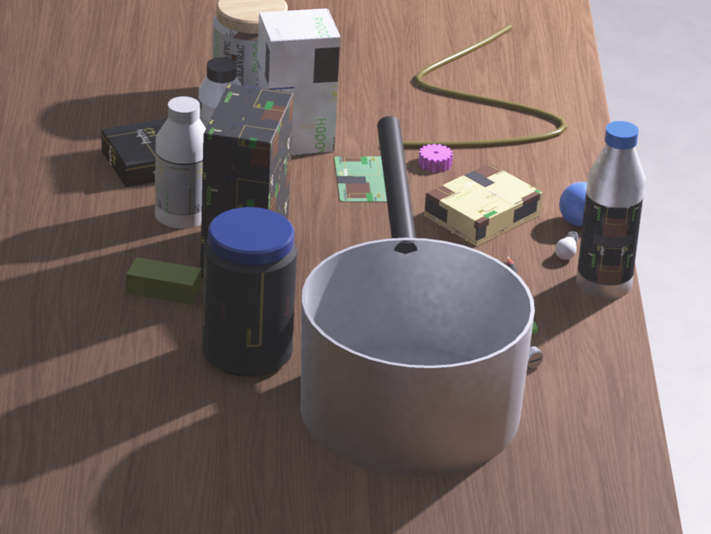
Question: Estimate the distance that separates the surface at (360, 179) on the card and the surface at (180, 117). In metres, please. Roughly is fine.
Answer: 0.2 metres.

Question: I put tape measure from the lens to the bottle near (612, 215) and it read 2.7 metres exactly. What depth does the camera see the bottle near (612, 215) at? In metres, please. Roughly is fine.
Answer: 2.7 metres.

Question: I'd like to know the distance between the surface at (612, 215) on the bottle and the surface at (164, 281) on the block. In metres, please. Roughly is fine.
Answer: 0.4 metres.

